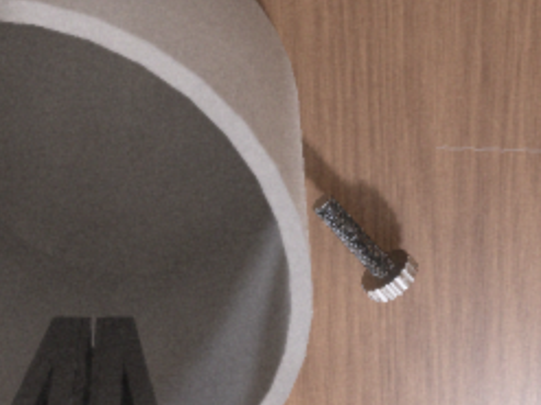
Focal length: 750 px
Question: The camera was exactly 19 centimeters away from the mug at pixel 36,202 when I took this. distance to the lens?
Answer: 19 centimeters

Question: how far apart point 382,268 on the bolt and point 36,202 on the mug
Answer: 8.9 centimeters

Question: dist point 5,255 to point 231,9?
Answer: 8.9 centimeters

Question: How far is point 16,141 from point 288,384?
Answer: 10.2 centimeters

